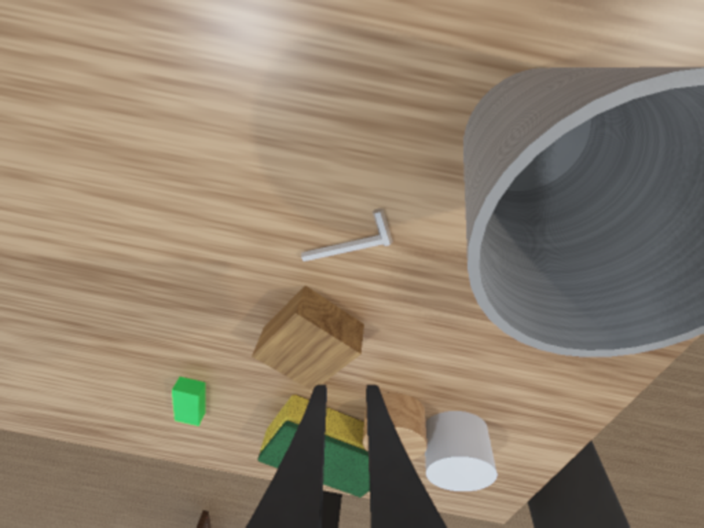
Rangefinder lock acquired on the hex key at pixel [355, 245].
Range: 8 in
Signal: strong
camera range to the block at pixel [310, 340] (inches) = 9
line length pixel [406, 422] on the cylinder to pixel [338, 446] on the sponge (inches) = 2
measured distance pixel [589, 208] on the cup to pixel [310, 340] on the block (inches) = 6
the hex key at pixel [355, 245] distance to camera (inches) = 8
